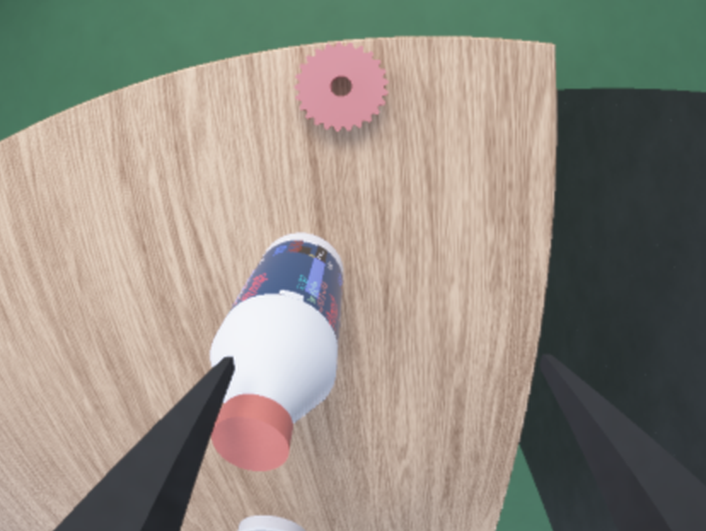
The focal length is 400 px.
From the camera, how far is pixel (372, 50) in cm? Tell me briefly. 23.2 centimetres.
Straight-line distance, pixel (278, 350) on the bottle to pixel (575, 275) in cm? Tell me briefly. About 84.1 centimetres, straight-line.
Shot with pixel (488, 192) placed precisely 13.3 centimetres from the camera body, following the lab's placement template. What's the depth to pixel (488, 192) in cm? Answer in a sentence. It's 13.3 centimetres.
